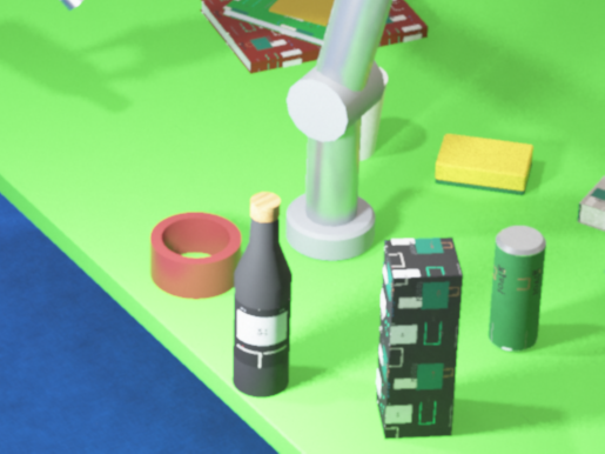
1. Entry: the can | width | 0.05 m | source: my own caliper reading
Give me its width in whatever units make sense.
That's given as 0.05 m.
